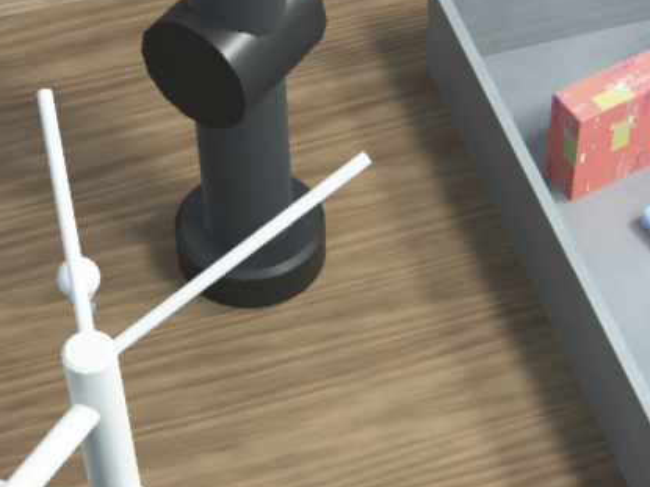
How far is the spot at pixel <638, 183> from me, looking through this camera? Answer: Its depth is about 1208 mm.
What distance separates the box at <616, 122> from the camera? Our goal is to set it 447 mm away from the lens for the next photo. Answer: Around 1166 mm.
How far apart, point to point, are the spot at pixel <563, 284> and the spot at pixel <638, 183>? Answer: About 145 mm, straight-line.
